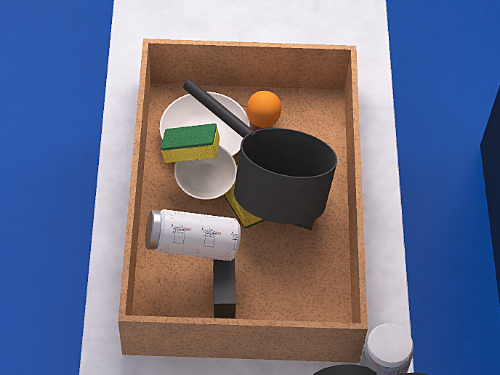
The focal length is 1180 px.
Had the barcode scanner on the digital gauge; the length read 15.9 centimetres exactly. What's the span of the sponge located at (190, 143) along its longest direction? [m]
Roughly 0.1 m at its longest.
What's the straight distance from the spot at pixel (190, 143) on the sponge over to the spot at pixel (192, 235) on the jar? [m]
Close to 0.2 m.
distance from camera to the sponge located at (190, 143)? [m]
Somewhere near 2.08 m.
